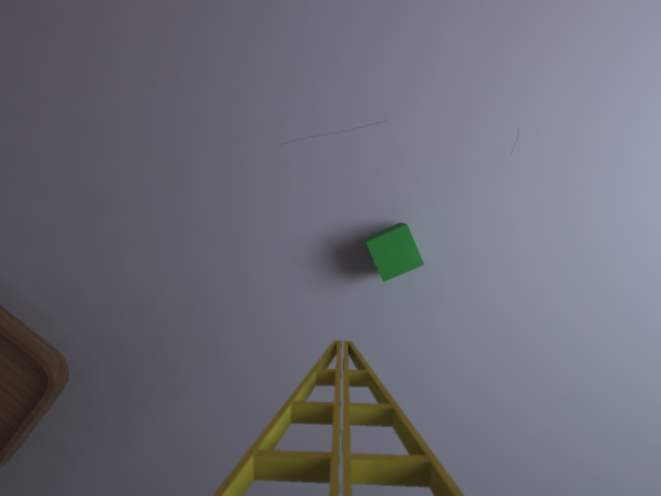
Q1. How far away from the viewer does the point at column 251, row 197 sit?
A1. 234 millimeters

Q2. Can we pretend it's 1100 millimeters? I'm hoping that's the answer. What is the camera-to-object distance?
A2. 234 millimeters

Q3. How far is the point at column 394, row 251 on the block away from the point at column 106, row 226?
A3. 204 millimeters

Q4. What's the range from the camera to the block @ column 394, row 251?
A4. 206 millimeters

